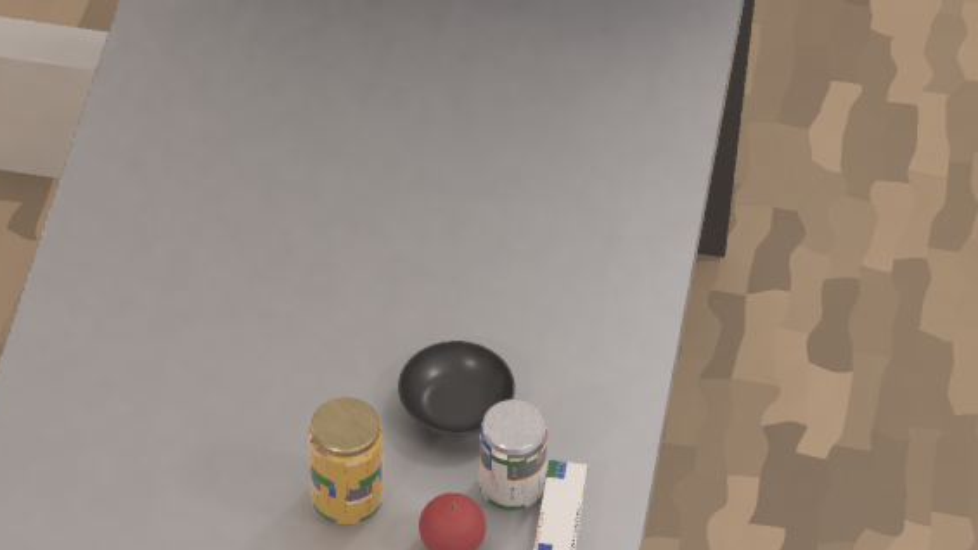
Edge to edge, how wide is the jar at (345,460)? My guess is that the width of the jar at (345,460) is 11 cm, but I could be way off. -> 9 cm
